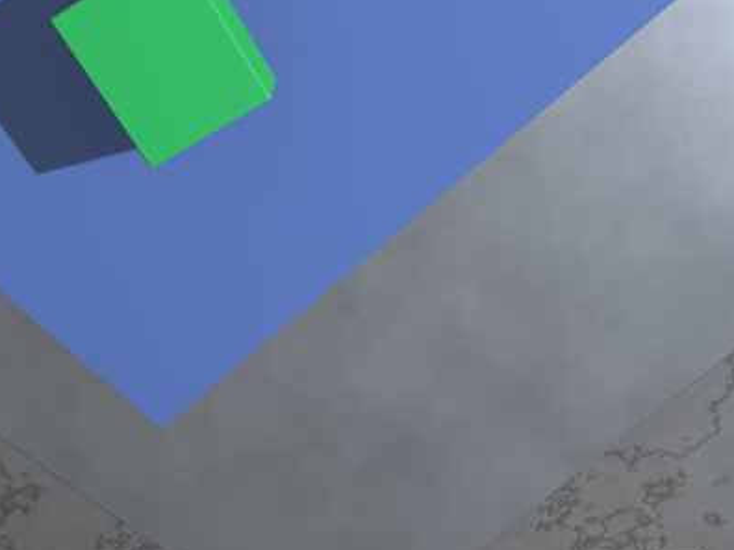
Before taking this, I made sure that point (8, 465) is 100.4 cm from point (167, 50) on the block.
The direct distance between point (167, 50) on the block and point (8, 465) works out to 100.4 cm.
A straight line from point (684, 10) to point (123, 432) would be 24 cm long.
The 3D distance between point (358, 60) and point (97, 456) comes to 17.6 cm.
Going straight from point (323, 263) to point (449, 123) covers 6.3 cm.
